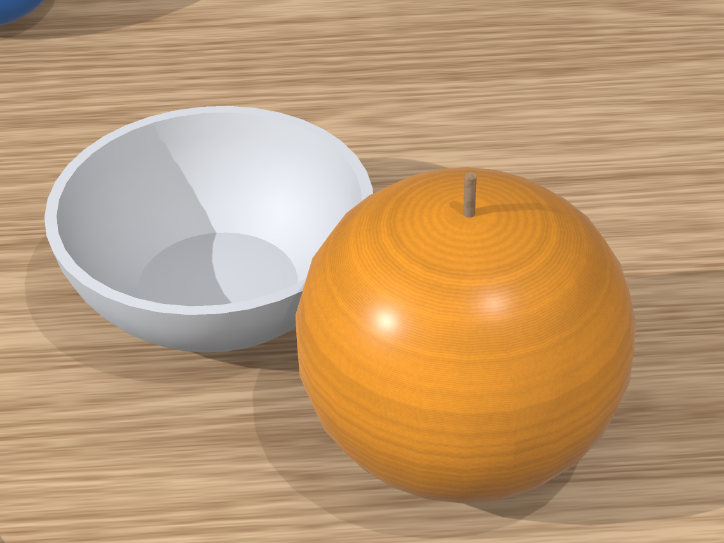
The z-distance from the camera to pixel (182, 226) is 44 centimeters.
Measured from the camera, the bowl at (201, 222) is 44 centimeters away.
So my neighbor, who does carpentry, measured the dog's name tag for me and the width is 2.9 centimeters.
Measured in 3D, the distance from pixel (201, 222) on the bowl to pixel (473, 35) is 13 centimeters.
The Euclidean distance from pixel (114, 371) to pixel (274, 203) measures 7 centimeters.
